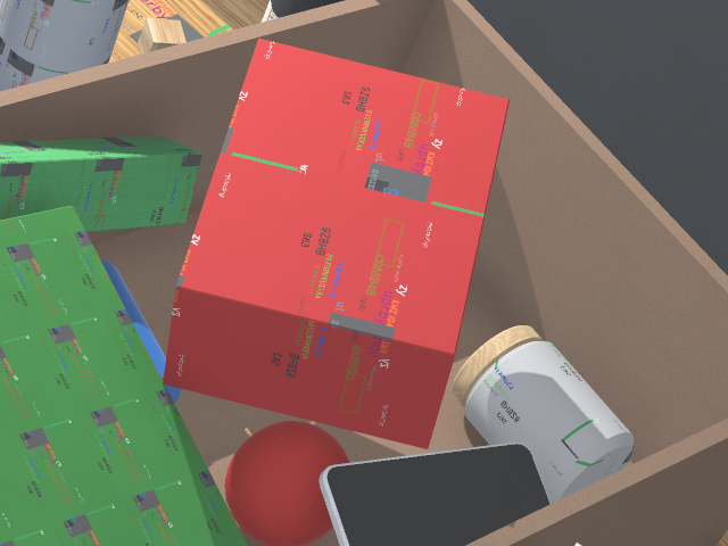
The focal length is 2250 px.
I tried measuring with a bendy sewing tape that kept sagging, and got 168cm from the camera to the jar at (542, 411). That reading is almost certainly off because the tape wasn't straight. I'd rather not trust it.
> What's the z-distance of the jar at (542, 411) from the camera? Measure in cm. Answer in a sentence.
The jar at (542, 411) is at a depth of 145cm.
